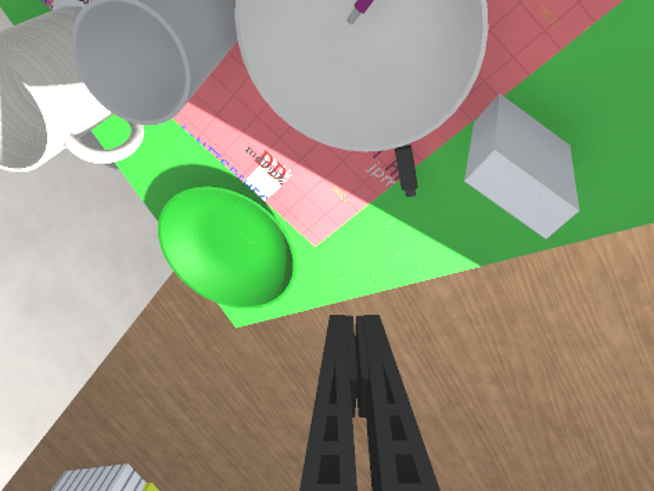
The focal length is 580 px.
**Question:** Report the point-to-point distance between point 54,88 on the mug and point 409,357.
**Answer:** 1.546 meters.

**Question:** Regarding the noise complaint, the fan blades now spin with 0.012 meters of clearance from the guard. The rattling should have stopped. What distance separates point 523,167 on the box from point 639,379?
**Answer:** 1.536 meters.

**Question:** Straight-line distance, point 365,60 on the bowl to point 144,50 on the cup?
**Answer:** 0.154 meters.

